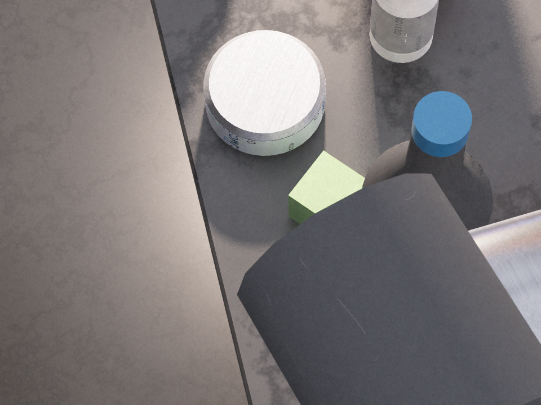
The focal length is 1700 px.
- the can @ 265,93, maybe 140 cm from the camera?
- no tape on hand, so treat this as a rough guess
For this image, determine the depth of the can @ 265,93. 117.1 cm
